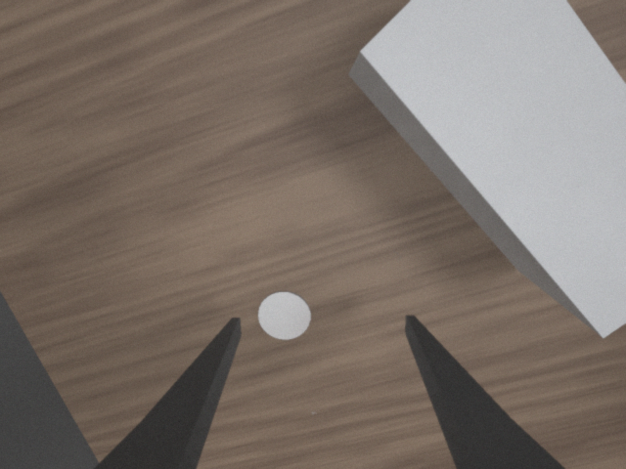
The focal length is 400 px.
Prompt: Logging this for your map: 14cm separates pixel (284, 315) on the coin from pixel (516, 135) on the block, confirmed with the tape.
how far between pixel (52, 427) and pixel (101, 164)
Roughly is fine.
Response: I get 17cm.

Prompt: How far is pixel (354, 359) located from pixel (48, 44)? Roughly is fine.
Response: It comes to 21cm.

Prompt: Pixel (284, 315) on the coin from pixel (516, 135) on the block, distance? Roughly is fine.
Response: It comes to 14cm.

